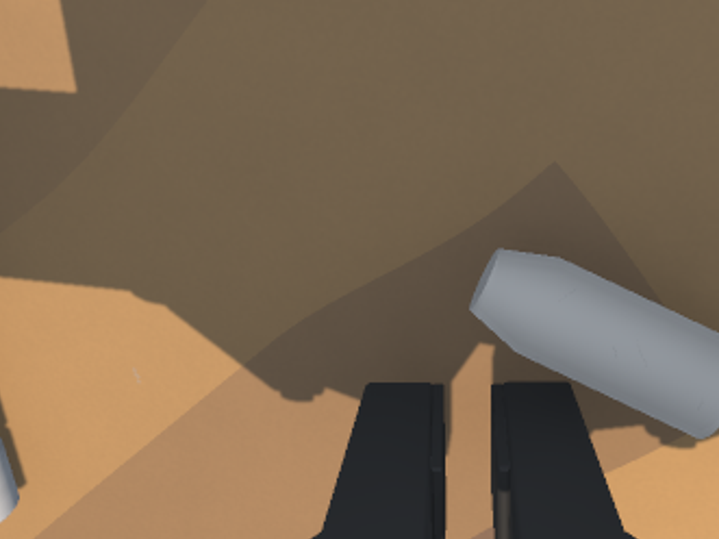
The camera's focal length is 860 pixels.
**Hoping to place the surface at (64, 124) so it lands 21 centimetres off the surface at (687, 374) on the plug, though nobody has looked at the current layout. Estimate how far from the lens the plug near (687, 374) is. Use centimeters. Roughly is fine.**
9 centimetres

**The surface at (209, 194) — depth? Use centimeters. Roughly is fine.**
11 centimetres

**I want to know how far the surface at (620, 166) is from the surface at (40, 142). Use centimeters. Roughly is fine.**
7 centimetres

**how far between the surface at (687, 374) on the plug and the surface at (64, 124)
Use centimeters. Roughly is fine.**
8 centimetres

